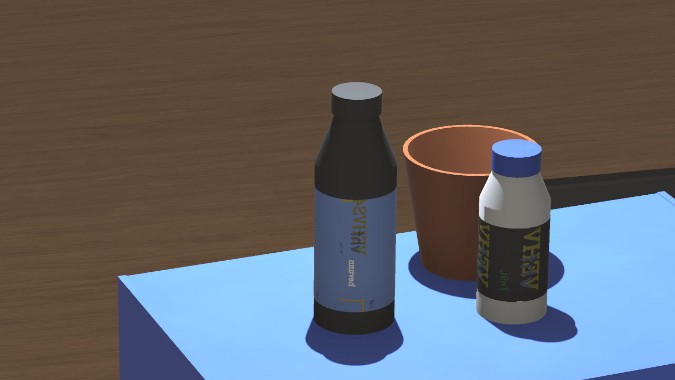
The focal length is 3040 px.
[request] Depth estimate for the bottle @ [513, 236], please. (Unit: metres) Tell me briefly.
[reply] That's 1.83 meters.
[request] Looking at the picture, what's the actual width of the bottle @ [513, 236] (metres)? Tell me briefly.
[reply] Somewhere near 0.04 meters.
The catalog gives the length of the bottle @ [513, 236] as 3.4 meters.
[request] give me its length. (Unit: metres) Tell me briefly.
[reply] About 0.11 meters, going by the photo. Is 3.4 meters a typo?
